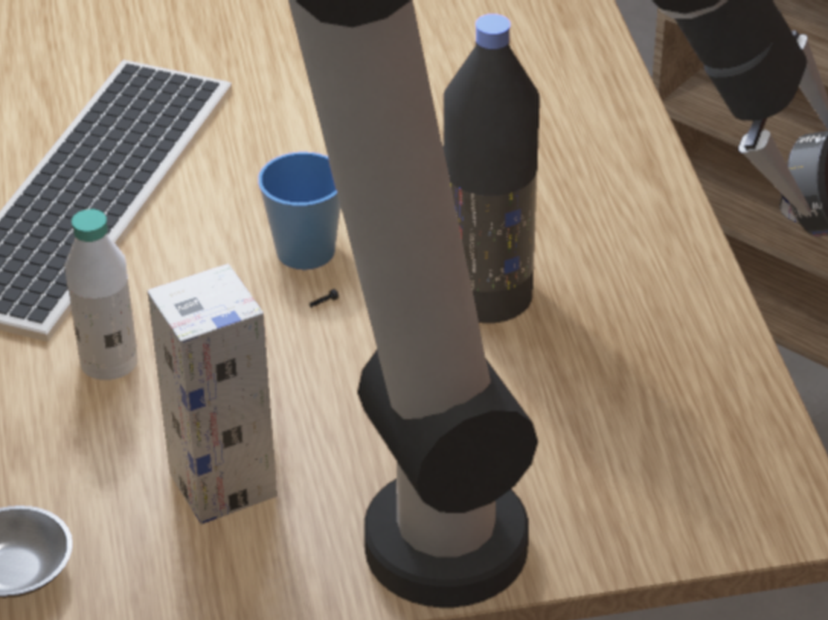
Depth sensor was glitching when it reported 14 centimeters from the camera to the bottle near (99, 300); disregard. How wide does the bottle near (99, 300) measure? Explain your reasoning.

Depth ≈ 193.8 cm
Endpoints: (70, 298), (128, 290)
Apparent size = √((128 - 70)² + (298 - 290)²) = 59 px
Focal length ≈ 2150 px
Actual size = depth · apparent size / focal length = 193.8 · 59 / 2150 = 5.3 cm
